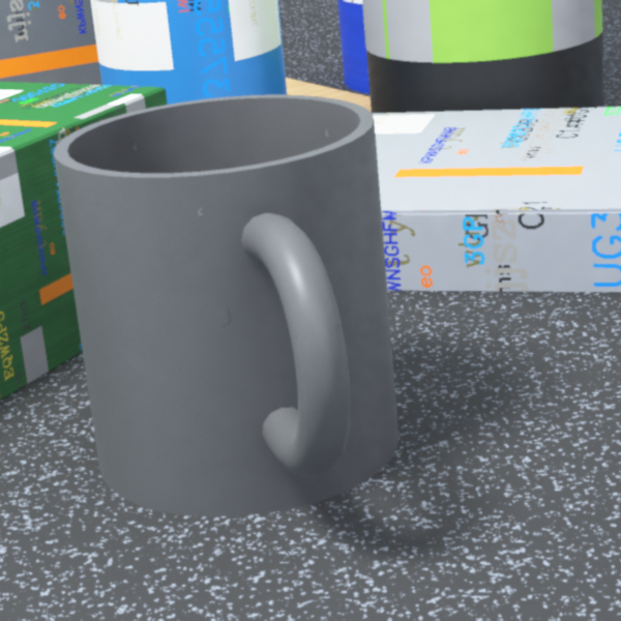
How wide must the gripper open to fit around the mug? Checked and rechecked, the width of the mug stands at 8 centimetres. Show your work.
Physical span ≈ 8.0 cm (your figure)
There's nothing to calculate: the width is 8.0 cm.
